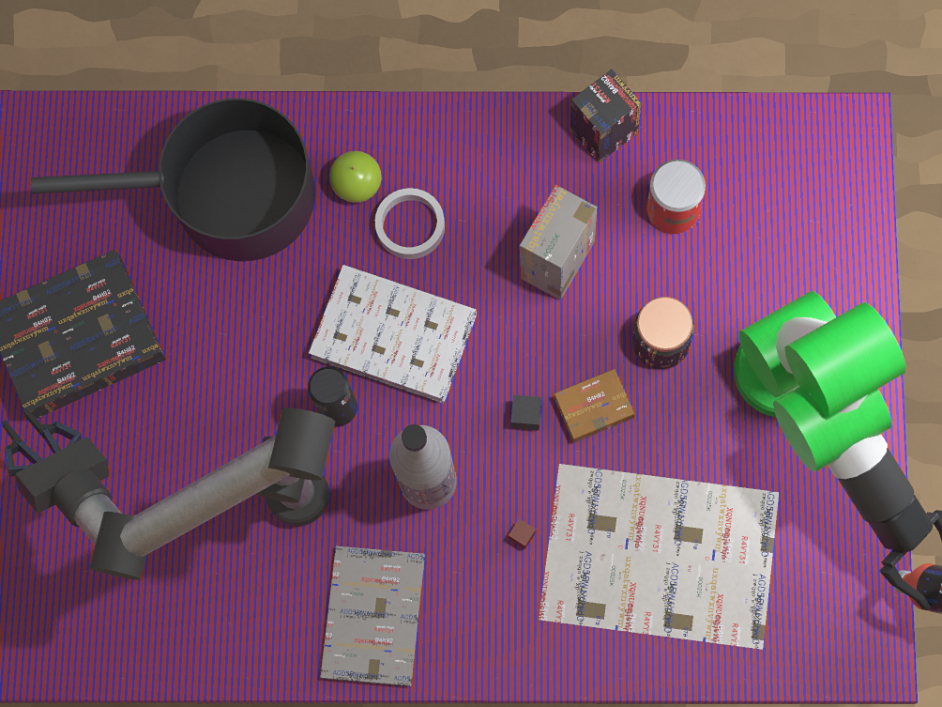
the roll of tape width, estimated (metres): 0.09
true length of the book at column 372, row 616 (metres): 0.17
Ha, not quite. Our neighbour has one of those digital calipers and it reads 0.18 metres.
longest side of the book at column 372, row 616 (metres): 0.18
